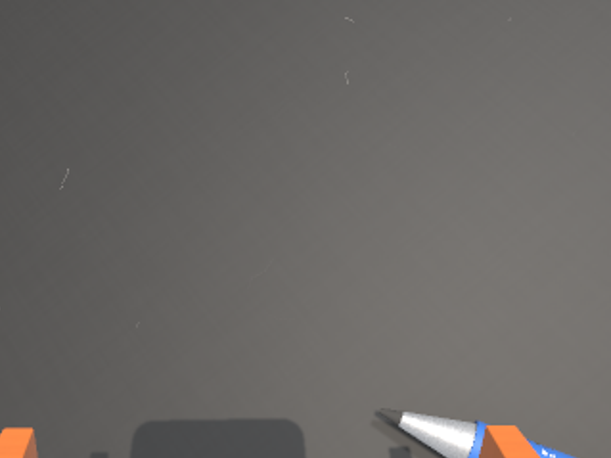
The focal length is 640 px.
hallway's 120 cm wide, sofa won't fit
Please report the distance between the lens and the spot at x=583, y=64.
About 25.7 cm.
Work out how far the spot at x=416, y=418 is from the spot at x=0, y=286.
About 16.7 cm.
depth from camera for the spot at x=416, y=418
About 20.8 cm.
